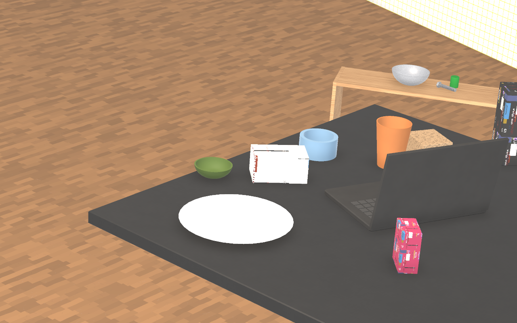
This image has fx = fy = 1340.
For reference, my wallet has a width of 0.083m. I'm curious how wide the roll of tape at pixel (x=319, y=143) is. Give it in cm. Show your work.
Distance from the camera: about 322.6 cm
Endpoints: (299, 144), (337, 144)
Size in pixels = 337 - 299 = 38 px
True size = distance from the camera * size in pixels / focal length = 322.6 * 38 / 1340 = 9.1 cm
